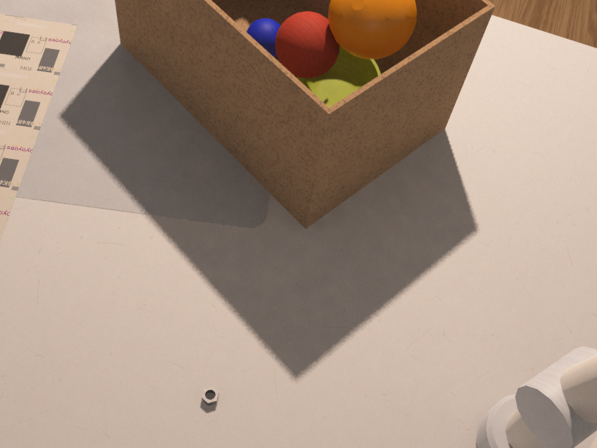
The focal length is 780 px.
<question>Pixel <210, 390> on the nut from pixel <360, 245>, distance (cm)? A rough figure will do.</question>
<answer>approximately 20 centimetres</answer>
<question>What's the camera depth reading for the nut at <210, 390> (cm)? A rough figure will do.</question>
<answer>approximately 64 centimetres</answer>
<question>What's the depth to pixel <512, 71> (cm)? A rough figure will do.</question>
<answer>approximately 88 centimetres</answer>
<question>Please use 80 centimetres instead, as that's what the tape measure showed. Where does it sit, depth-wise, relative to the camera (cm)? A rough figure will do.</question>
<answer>80 centimetres</answer>
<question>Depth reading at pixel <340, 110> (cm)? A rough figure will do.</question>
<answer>approximately 55 centimetres</answer>
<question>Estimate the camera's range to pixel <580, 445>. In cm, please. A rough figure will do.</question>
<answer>approximately 60 centimetres</answer>
